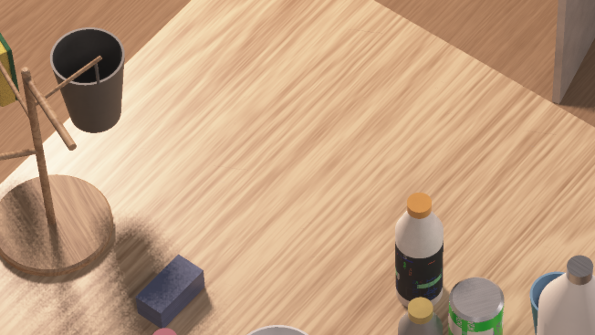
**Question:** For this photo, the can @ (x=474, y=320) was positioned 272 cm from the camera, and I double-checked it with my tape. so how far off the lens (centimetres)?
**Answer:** I'll go with the given 272 cm.

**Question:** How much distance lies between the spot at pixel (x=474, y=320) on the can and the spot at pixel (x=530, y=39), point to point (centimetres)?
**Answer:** 135 cm

